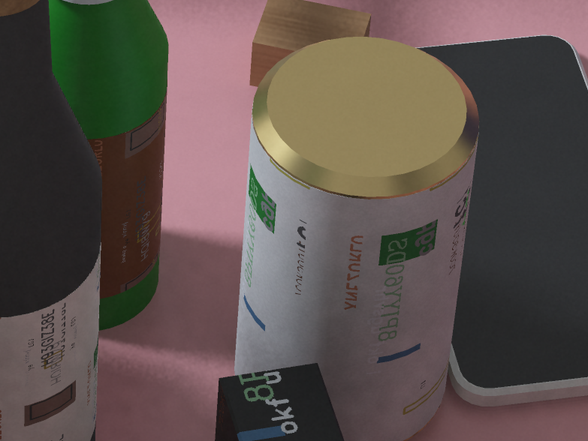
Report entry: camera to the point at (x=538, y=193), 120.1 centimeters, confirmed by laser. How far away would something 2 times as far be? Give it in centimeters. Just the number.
240.2
